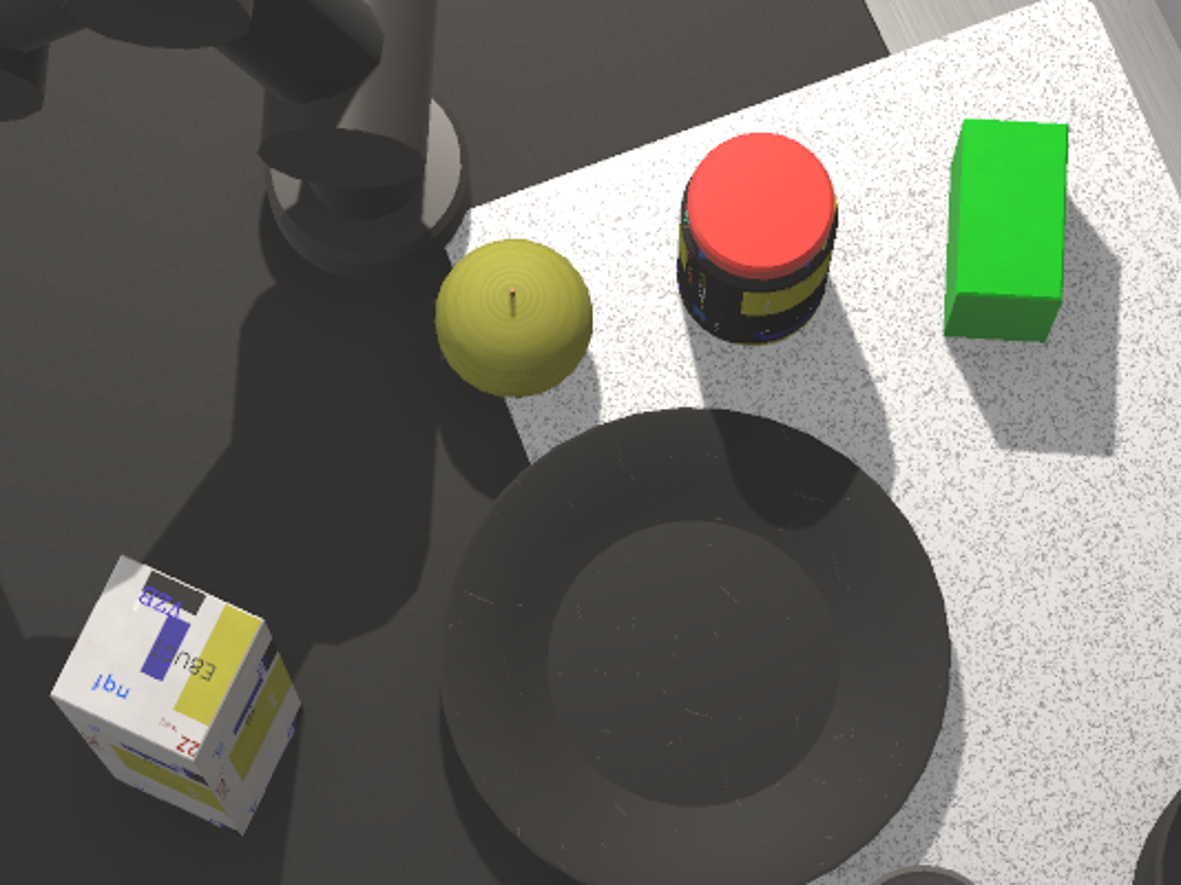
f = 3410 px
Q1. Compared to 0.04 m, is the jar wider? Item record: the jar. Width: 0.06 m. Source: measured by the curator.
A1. Yes

